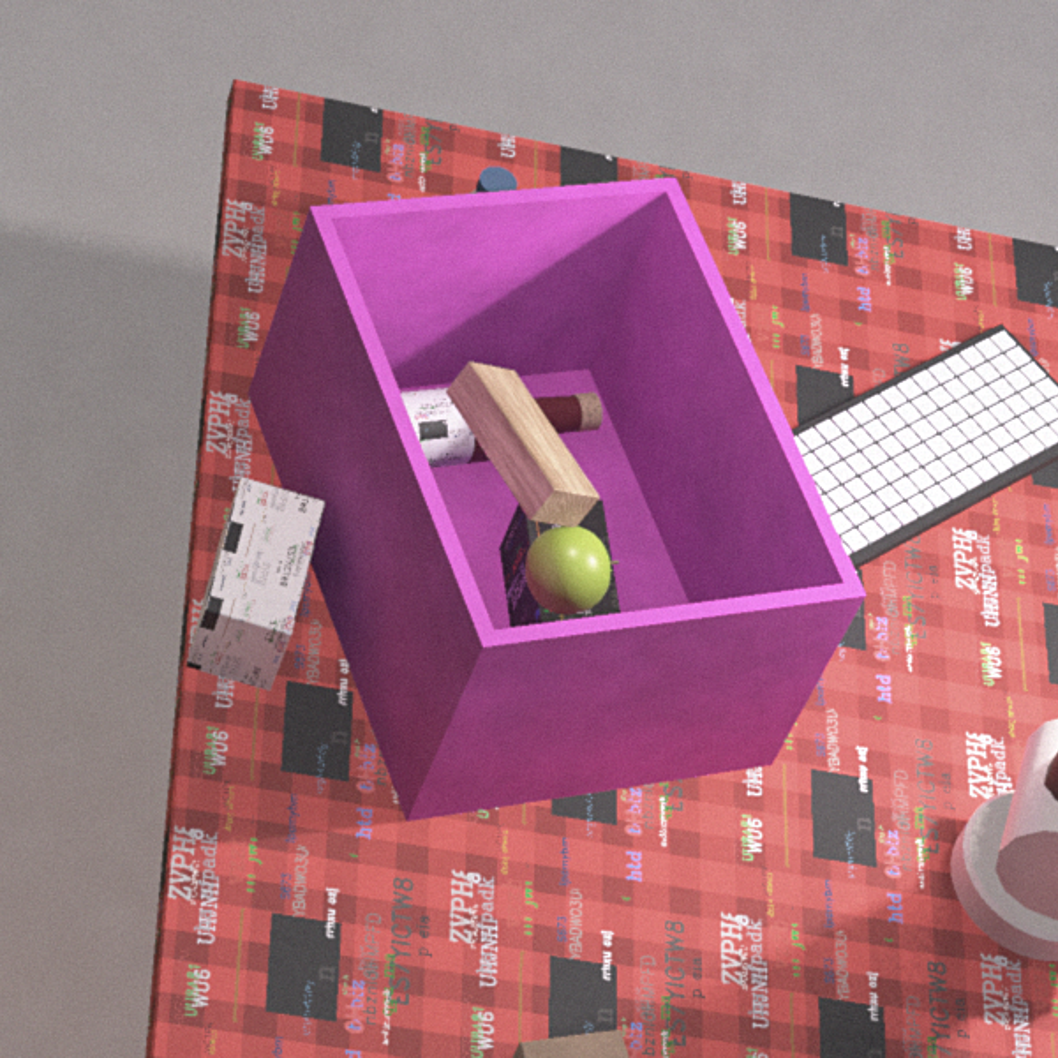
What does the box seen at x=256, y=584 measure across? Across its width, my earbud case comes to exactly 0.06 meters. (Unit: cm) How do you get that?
Distance from the camera ~ 289.9 cm
Edge pixels: (212, 572), (301, 596)
Size in the image = sqrt((301 - 212)**2 + (596 - 572)**2) = 92 px
Focal length ~ 4000 px
Physical size = distance from the camera * size in the image / focal length = 289.9 * 92 / 4000 = 6.7 cm
